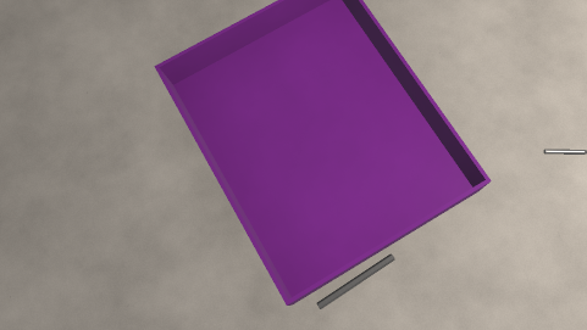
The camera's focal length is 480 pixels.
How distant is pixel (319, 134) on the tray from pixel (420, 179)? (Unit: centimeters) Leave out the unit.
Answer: 7.9
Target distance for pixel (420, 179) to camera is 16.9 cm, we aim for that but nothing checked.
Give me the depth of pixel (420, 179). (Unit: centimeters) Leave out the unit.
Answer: 32.7
